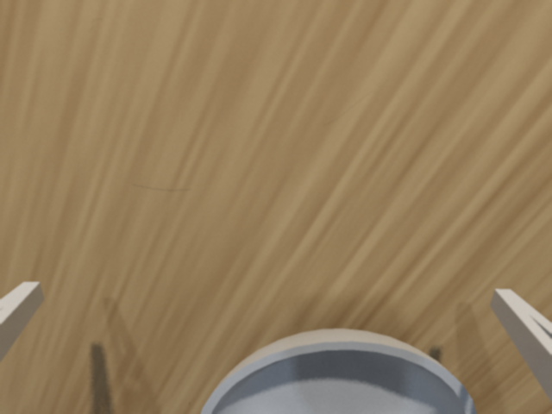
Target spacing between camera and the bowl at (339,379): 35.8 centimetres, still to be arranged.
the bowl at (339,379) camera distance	14.1 centimetres
